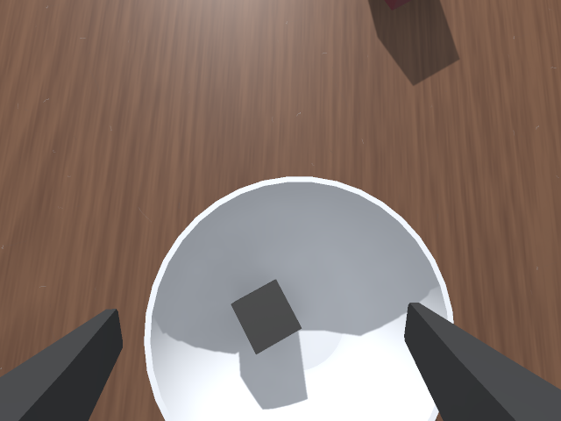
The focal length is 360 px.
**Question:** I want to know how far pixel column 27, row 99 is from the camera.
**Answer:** 9.8 inches from the camera.

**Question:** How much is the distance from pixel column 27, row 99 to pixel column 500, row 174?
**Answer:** About 13.2 inches.

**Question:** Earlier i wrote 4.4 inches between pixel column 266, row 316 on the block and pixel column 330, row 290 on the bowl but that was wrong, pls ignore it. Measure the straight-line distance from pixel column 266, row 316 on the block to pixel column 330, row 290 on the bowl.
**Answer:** Straight line: 2 inches.

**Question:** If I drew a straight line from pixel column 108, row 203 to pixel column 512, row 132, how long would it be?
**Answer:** I get 11.3 inches.

